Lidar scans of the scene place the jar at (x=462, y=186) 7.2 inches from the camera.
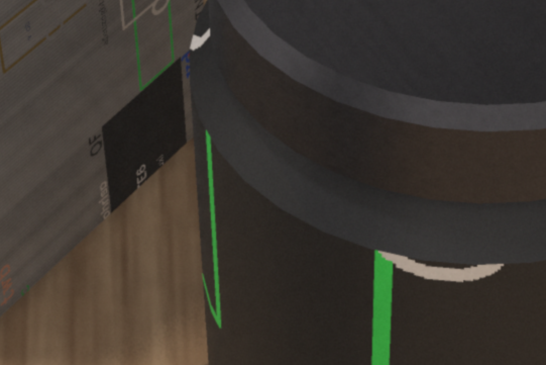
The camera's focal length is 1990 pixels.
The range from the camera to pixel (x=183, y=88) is 11.2 inches.
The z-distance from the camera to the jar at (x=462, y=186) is 7.2 inches.
